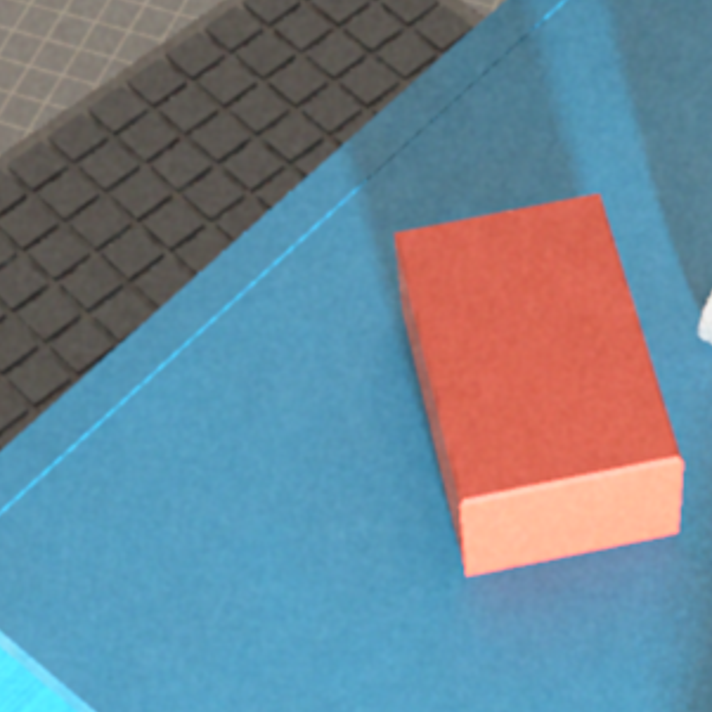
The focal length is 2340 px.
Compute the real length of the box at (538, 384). about 6.8 centimetres
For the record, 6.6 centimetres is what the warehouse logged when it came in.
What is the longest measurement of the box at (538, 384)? 6.6 centimetres
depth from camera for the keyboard about 82.5 centimetres
